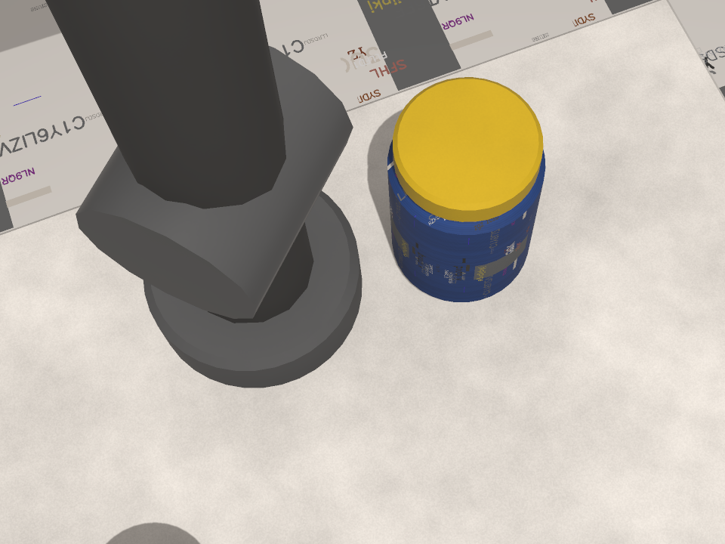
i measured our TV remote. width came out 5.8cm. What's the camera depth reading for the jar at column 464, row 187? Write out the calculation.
Physical span ≈ 6.2 cm
Edge pixels: (389, 189), (541, 189)
Apparent span = 541 - 389 = 152 px
Focal length ≈ 1160 px
Distance from the camera = focal length × physical span / apparent span = 1160 × 6.2 / 152 = 47.3 cm
